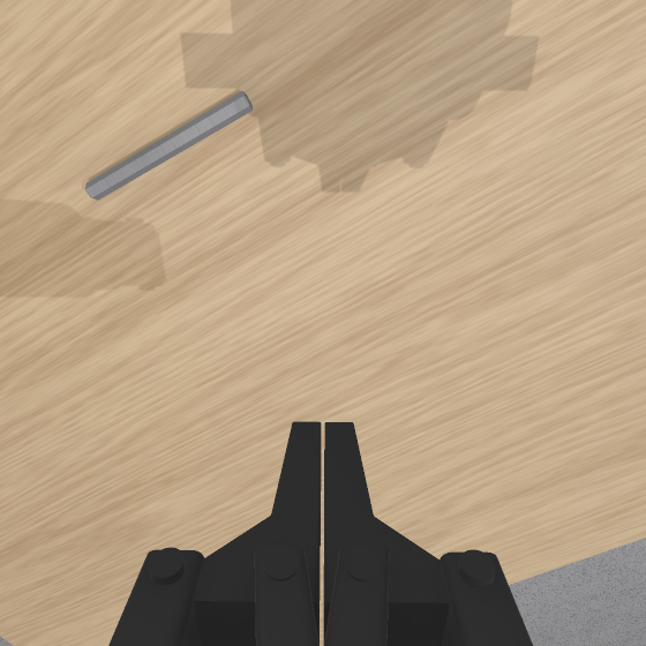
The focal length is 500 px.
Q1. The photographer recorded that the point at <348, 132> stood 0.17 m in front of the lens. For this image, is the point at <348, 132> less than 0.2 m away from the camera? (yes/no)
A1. Yes

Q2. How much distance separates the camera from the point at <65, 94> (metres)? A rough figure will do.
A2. 0.17 m

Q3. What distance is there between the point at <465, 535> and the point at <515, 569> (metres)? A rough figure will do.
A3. 0.04 m

